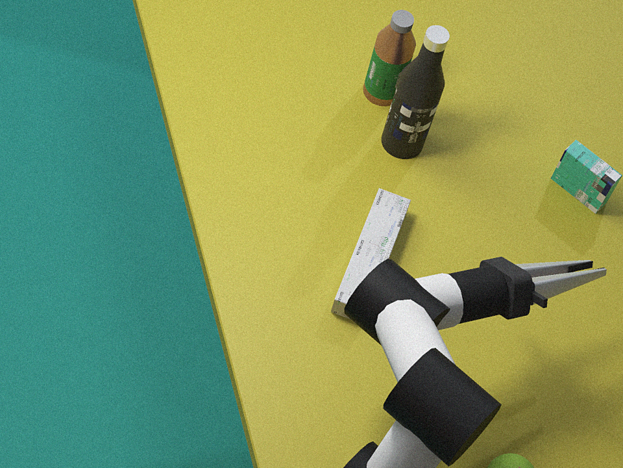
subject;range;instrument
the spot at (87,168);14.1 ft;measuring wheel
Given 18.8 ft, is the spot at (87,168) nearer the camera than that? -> yes
